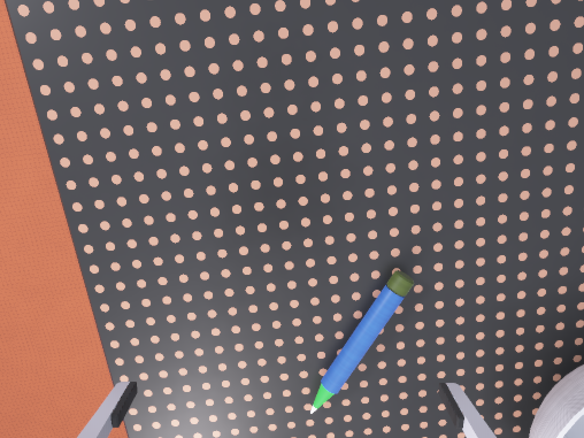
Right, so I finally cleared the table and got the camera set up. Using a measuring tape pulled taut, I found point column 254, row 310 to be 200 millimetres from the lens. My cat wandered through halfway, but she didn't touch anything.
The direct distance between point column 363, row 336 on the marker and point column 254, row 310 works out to 53 millimetres.
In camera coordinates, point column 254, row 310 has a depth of 200 millimetres.
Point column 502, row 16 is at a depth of 167 millimetres.
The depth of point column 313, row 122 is 176 millimetres.
